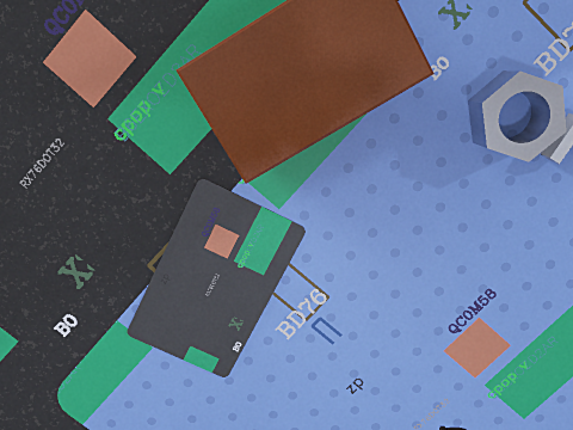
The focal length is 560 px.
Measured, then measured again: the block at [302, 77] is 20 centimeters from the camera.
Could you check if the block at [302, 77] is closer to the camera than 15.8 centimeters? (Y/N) N
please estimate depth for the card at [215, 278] 29.7 centimeters
